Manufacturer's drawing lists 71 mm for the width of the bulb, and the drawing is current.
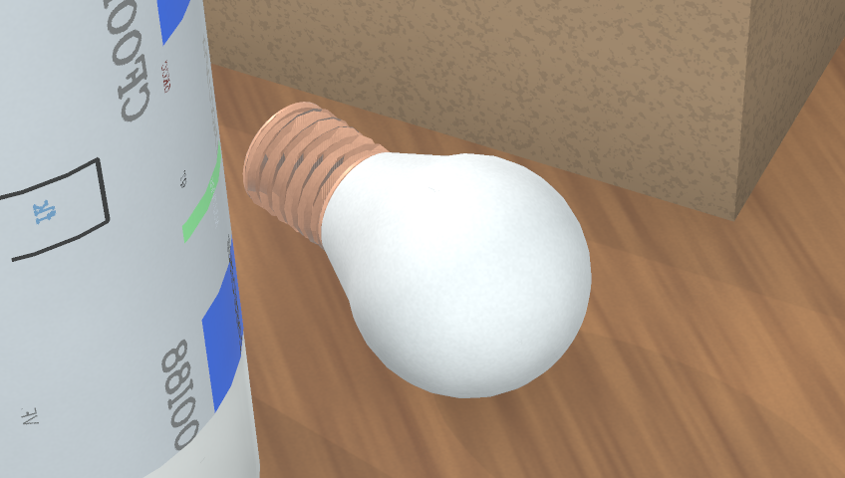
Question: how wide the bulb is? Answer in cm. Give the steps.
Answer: True span = 7.1 cm (as stated)
No estimate is needed, so the answer is 7.1 cm.
